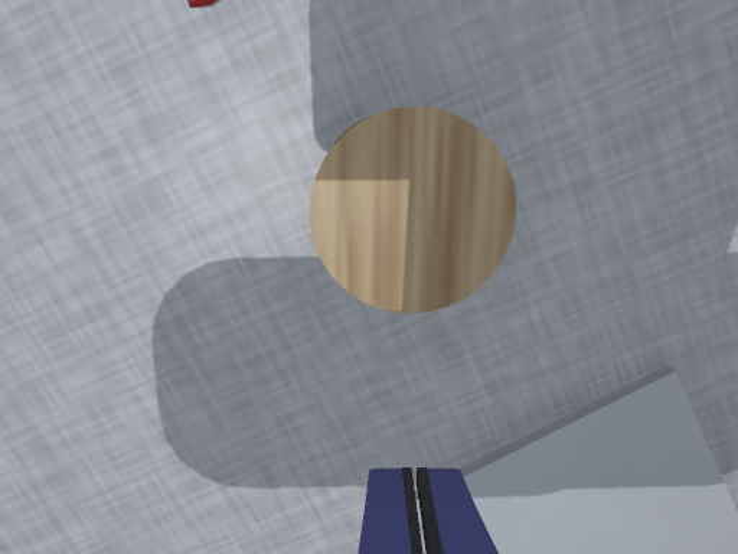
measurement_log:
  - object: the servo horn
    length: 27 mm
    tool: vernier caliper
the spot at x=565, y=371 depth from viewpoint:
190 mm
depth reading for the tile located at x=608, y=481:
196 mm
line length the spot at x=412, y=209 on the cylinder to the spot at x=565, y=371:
99 mm
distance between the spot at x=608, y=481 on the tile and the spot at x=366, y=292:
127 mm
